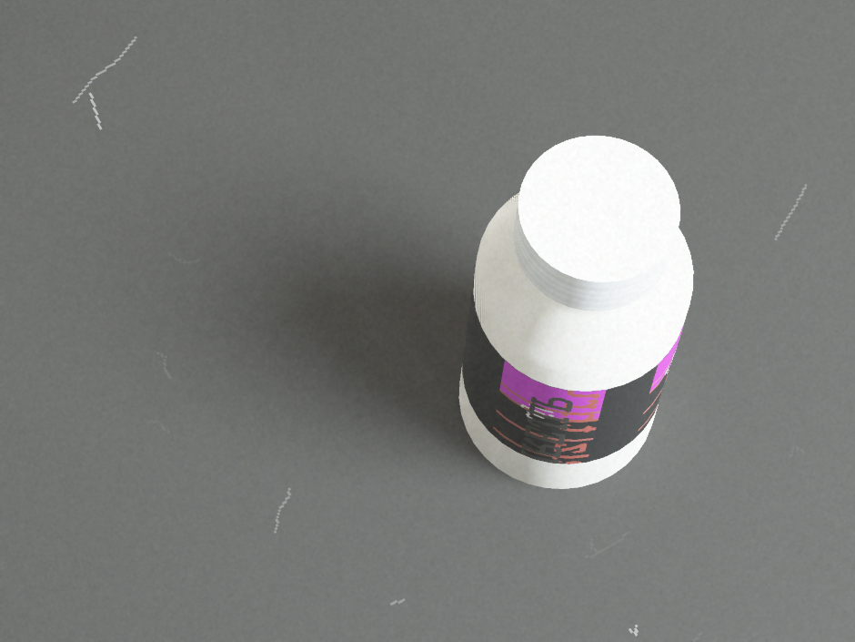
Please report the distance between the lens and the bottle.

51.2 cm

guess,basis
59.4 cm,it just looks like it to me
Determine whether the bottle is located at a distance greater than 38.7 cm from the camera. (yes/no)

yes

